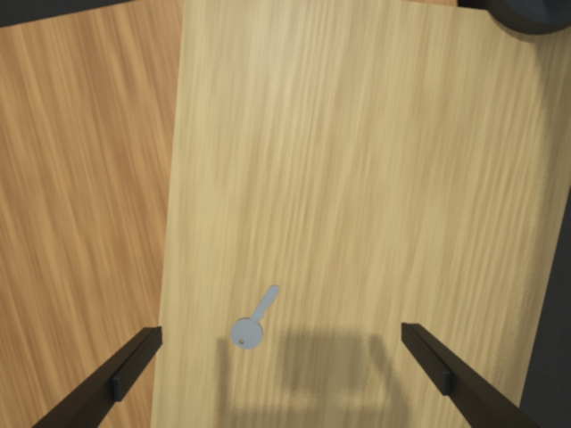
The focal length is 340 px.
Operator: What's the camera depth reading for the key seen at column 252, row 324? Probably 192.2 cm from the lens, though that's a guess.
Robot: 26.3 cm
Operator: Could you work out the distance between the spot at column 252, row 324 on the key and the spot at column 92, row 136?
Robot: 18.3 cm
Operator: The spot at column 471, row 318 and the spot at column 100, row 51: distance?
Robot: 33.6 cm
